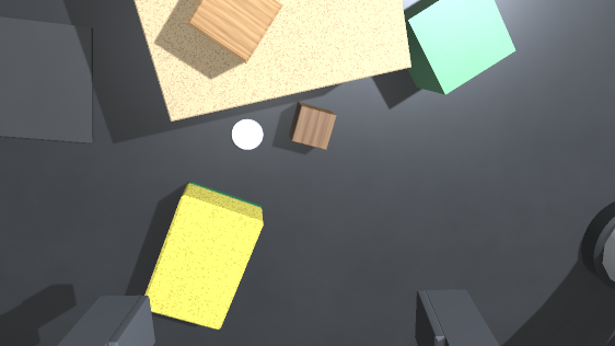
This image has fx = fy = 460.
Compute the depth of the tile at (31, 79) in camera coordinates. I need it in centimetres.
34 cm.
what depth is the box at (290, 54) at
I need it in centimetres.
27 cm.
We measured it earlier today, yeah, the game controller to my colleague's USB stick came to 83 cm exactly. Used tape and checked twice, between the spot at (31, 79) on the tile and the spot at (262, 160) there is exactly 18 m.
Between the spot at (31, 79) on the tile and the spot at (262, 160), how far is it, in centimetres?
Roughly 18 cm. The 18 m figure must have the wrong number or unit.
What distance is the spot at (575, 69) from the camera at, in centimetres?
39 cm.
